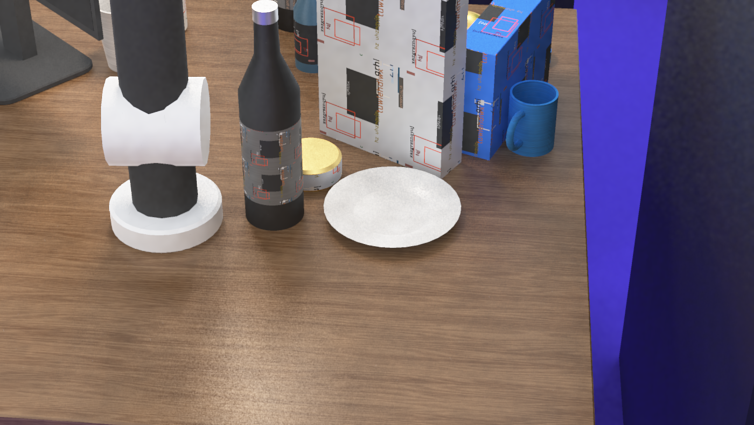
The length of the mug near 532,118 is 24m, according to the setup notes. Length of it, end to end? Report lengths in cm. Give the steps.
24m can't be right, so I'll go by the picture.
Depth ≈ 197.2 cm
Opposite edges: (528, 156), (535, 80)
Size in pixels = √((535 − 528)² + (156 − 80)²) = 76 px
Focal length ≈ 1440 px
Physical size = depth × size in pixels ÷ focal length = 197.2 × 76 ÷ 1440 = 10.4 cm
